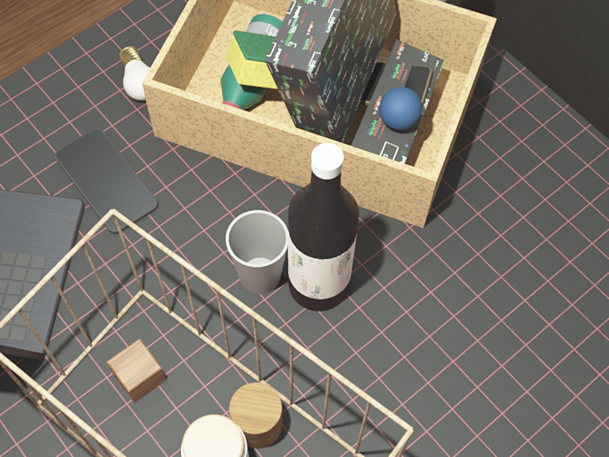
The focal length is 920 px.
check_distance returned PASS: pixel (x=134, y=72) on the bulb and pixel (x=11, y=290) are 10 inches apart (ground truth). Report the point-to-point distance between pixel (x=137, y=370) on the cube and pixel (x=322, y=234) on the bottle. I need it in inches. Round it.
8
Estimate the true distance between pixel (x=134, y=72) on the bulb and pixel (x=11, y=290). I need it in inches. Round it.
10
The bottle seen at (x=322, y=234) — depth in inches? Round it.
29
